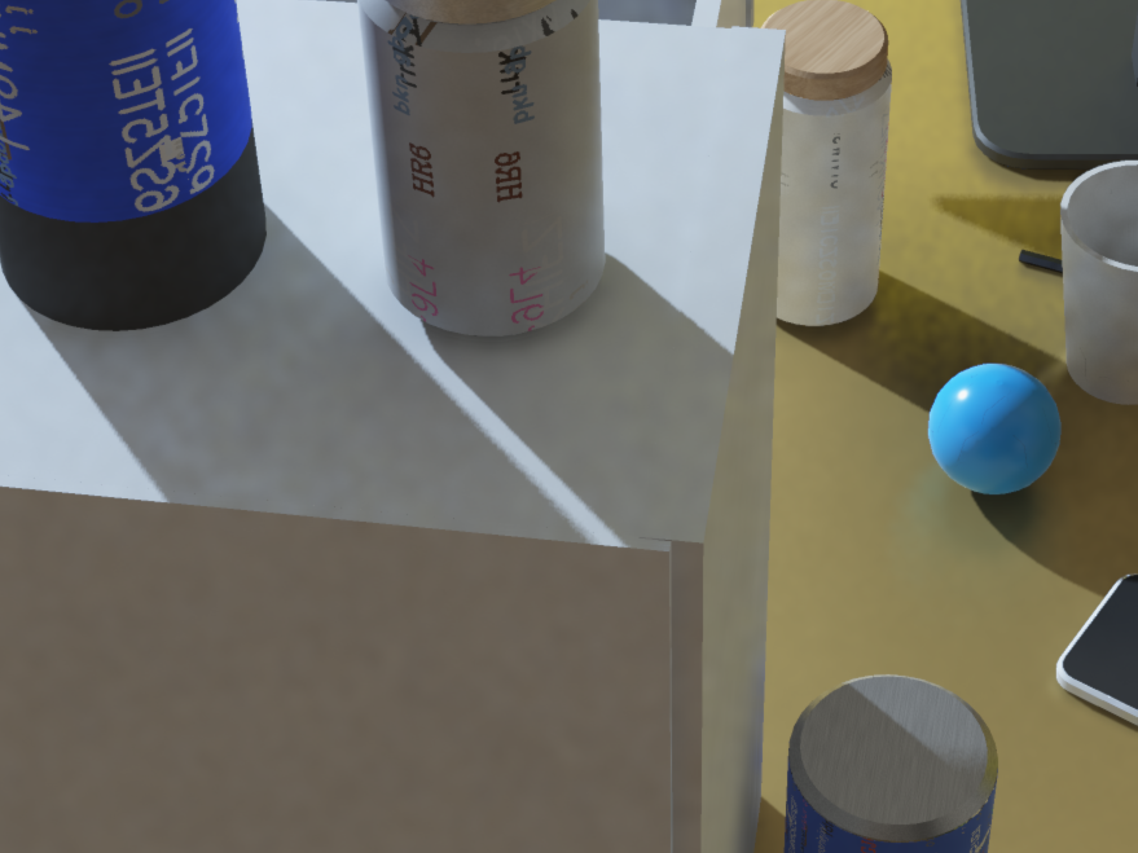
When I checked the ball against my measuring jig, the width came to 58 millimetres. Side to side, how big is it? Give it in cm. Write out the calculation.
Actual size = 5.8 cm (from the question)
There's nothing to calculate: the width is 5.8 cm.
